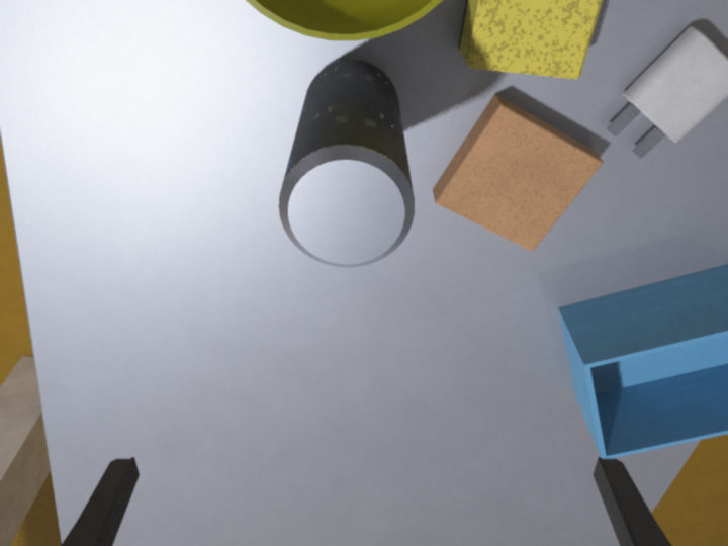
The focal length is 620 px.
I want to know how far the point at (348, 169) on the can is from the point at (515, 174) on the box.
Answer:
Somewhere around 0.155 meters.
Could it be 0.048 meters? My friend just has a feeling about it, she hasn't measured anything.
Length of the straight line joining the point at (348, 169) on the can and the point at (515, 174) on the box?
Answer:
roughly 0.155 meters
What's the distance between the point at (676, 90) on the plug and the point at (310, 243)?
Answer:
My estimate is 0.222 meters.
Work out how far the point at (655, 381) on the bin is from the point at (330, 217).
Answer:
0.333 meters
